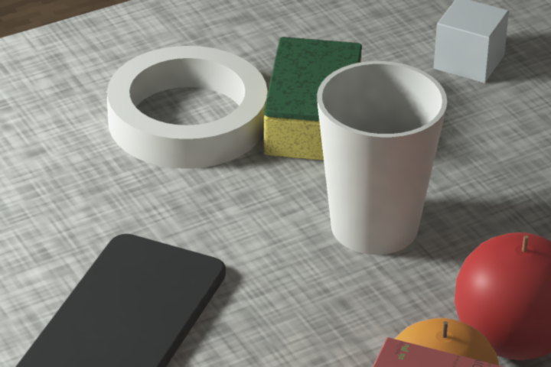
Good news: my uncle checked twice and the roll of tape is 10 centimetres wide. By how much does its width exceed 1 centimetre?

It works out to 9 centimetres.

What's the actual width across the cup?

6.6 centimetres wide.

